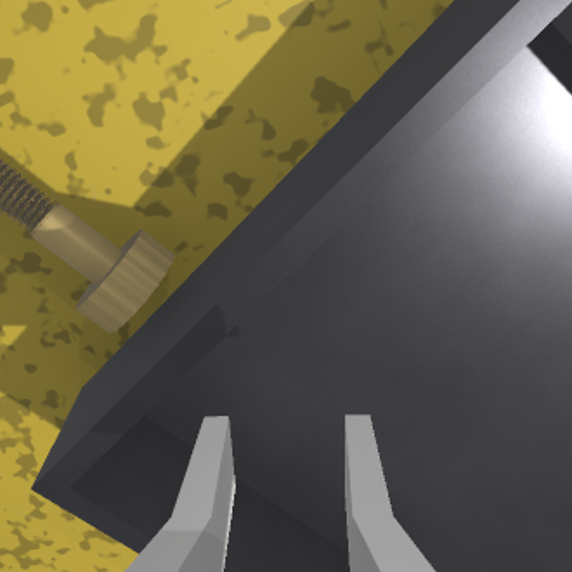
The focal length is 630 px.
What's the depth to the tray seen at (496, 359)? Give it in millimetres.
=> ~206 mm
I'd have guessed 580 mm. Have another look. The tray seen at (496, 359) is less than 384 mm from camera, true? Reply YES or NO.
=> YES
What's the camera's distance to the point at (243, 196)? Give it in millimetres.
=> ~184 mm
